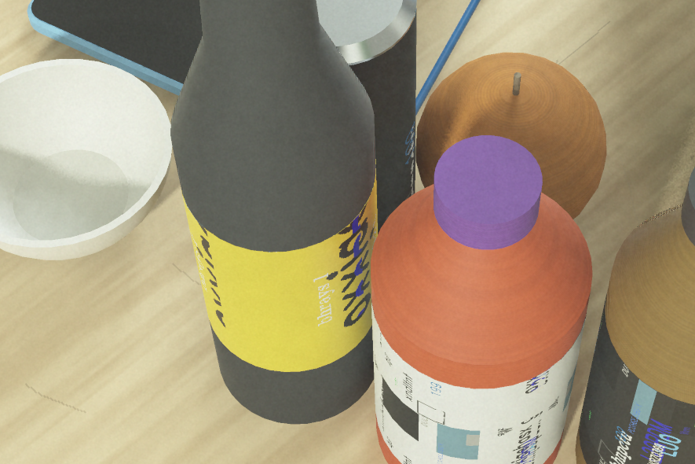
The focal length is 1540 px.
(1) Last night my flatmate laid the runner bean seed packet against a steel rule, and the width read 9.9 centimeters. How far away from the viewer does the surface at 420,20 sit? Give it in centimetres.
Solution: 65.4 centimeters.
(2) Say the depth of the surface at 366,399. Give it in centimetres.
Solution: 55.7 centimeters.
